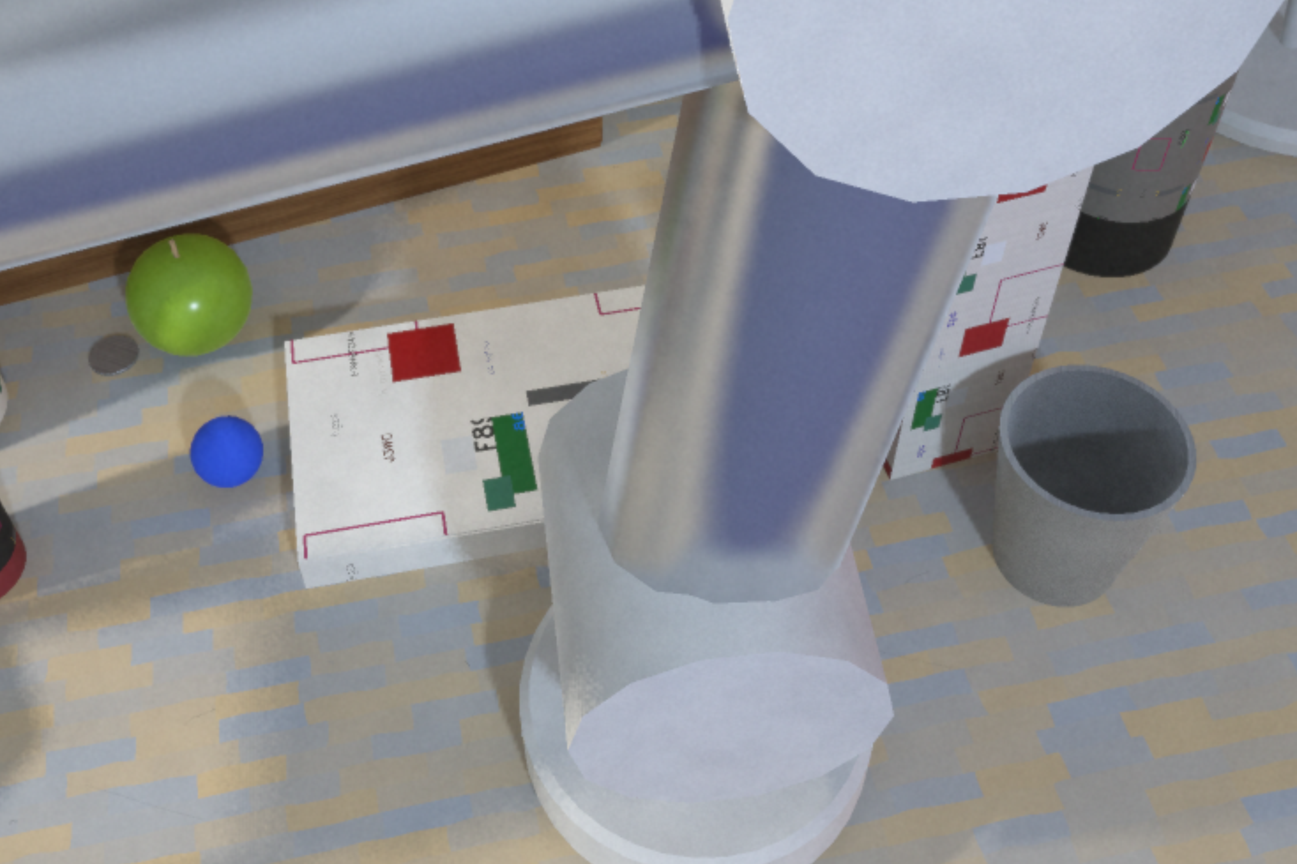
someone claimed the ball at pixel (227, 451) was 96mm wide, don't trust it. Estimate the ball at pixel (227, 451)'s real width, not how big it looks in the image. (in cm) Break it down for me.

Depth: about 66.5 cm
Edge pixels: (191, 451), (262, 451)
Apparent size = 262 - 191 = 71 px
Focal length: about 1500 px
True size = depth * apparent size / focal length = 66.5 * 71 / 1500 = 3.1 cm
